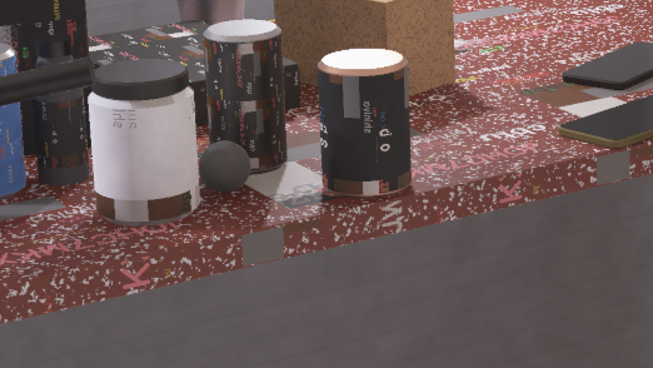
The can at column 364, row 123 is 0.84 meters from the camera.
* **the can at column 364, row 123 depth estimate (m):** 0.84
